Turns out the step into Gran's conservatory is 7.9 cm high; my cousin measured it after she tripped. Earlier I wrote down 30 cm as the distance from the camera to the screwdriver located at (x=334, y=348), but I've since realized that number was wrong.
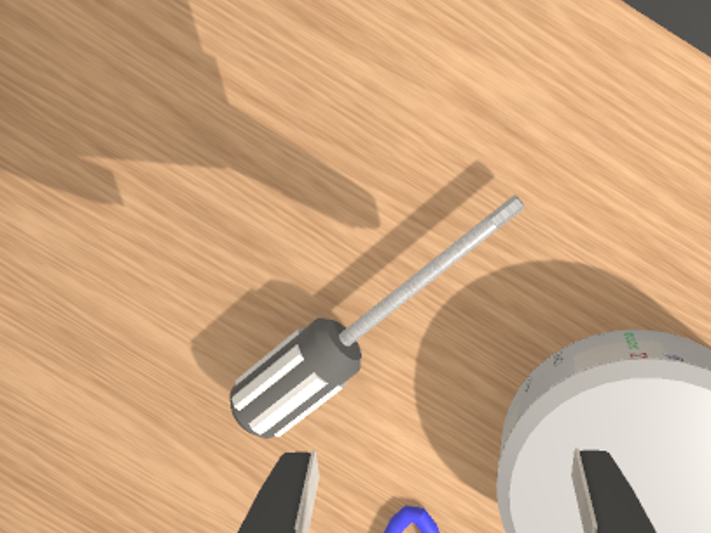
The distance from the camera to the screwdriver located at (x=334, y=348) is 21.8 cm.
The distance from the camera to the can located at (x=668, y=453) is 18.4 cm.
